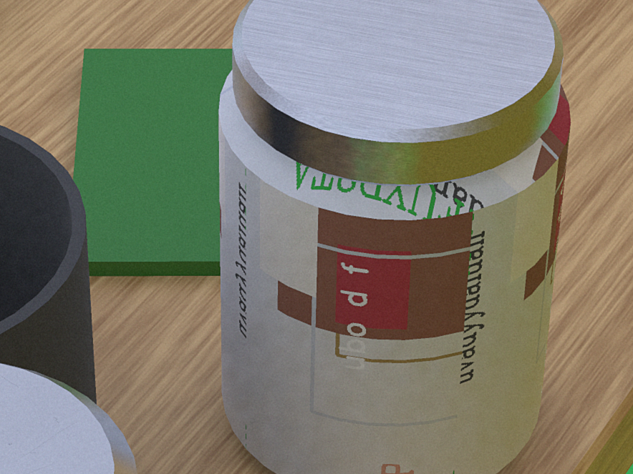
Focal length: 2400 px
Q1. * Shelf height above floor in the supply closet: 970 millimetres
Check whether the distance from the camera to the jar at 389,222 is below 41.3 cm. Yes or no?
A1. No

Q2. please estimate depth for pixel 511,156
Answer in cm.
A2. 50.6 cm

